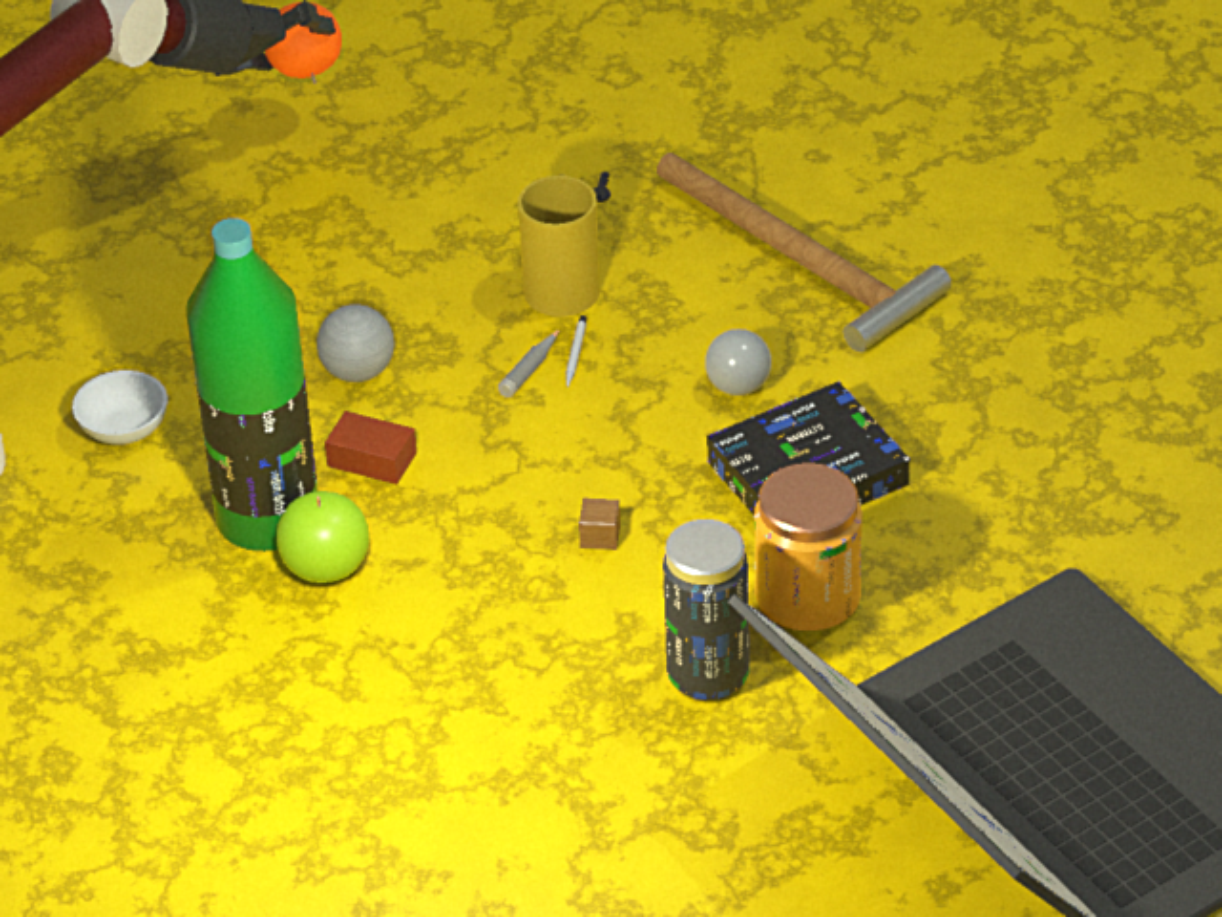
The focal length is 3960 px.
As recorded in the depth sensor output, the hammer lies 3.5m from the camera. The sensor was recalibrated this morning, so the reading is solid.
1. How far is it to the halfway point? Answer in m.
1.75m
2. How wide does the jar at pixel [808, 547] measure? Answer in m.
0.08m
